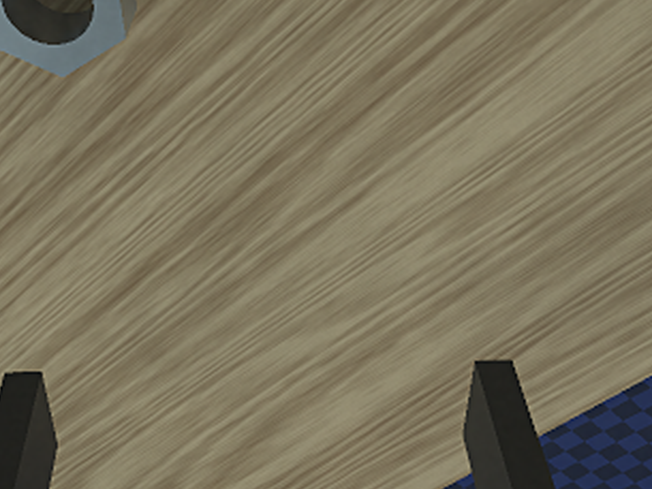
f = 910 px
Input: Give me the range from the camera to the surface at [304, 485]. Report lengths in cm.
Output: 25.9 centimetres
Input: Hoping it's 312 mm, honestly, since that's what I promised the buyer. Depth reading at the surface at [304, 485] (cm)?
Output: 25.9 centimetres
